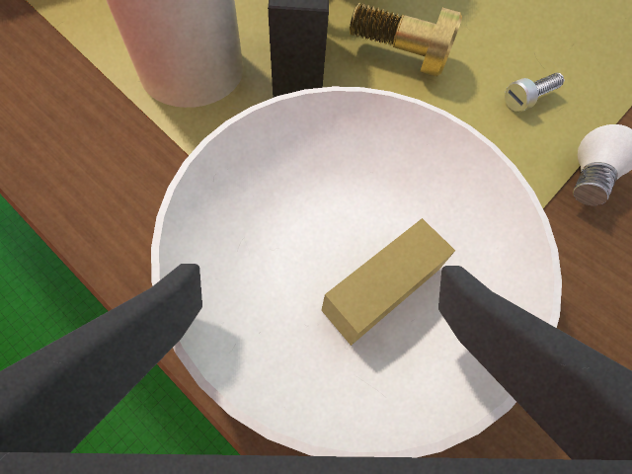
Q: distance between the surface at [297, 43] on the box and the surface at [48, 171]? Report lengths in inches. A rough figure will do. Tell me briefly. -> It comes to 6 in.
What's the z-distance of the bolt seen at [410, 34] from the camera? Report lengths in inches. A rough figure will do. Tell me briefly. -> Depth: 10 in.
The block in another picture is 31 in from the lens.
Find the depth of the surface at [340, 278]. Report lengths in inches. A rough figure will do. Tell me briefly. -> Around 8 in.
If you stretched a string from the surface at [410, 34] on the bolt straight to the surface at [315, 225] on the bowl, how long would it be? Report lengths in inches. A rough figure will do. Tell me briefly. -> Looks like 5 in.
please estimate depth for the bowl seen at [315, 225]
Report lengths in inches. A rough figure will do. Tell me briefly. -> Depth: 8 in.
